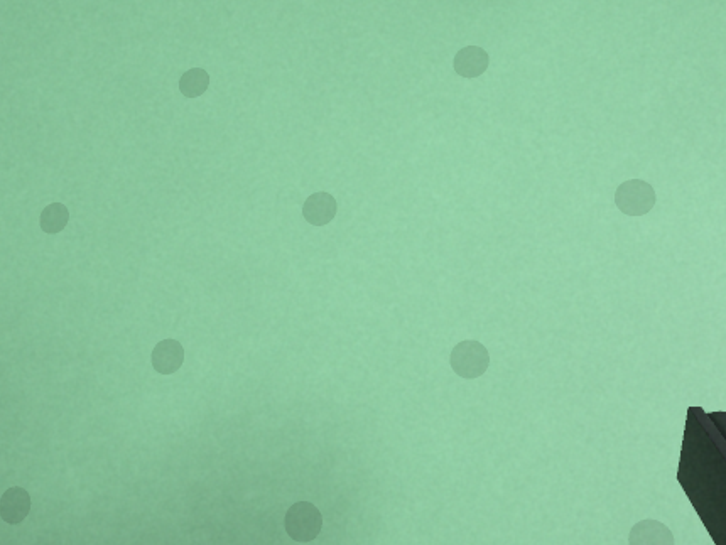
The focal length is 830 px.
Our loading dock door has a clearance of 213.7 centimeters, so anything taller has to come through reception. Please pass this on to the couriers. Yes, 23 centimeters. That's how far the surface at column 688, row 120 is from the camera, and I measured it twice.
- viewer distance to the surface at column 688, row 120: 23 centimeters.
